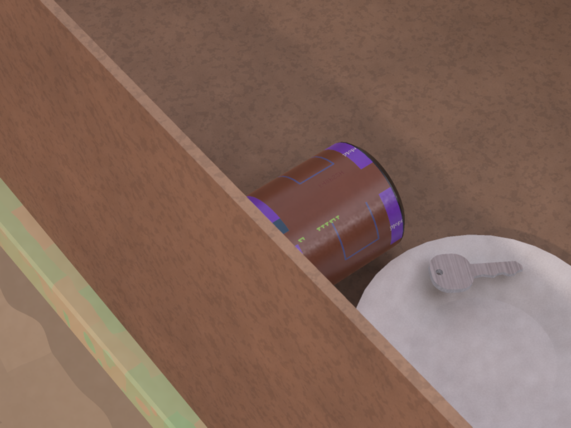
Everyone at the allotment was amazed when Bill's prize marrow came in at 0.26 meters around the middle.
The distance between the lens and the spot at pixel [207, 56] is 0.81 meters.
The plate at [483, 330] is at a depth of 0.67 meters.
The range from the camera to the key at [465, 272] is 0.67 meters.
